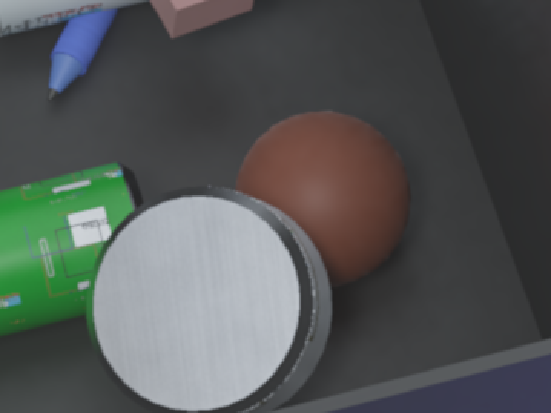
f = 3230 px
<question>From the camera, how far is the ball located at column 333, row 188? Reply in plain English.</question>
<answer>The depth of the ball located at column 333, row 188 is 1193 mm.</answer>
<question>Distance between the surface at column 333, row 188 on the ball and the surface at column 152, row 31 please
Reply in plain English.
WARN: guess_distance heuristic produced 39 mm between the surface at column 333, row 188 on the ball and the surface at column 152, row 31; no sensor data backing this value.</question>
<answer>The 3D distance between the surface at column 333, row 188 on the ball and the surface at column 152, row 31 comes to 146 mm.</answer>
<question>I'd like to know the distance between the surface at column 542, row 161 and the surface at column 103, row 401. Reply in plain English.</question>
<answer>The 3D distance between the surface at column 542, row 161 and the surface at column 103, row 401 comes to 197 mm.</answer>
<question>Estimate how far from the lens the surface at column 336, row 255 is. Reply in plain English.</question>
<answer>The surface at column 336, row 255 sits 1200 mm from the camera.</answer>
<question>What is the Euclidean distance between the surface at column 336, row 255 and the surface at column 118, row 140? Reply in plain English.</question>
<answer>The 3D distance between the surface at column 336, row 255 and the surface at column 118, row 140 comes to 124 mm.</answer>
